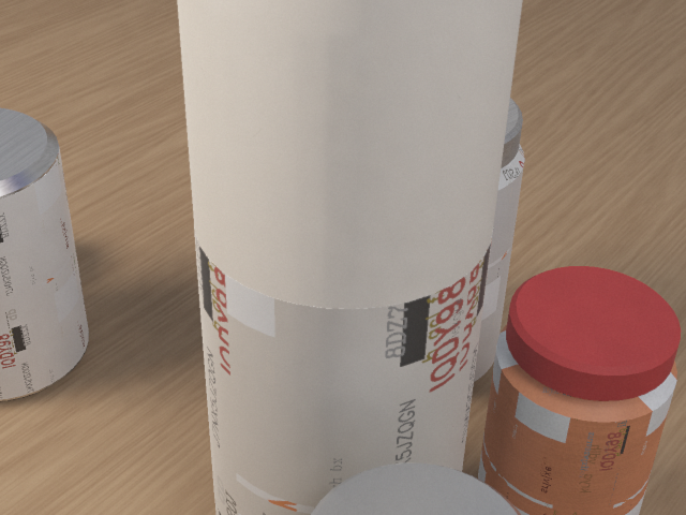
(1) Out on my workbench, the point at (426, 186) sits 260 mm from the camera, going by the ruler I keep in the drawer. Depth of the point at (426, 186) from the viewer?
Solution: 260 mm
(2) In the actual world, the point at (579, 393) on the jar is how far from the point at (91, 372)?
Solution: 236 mm
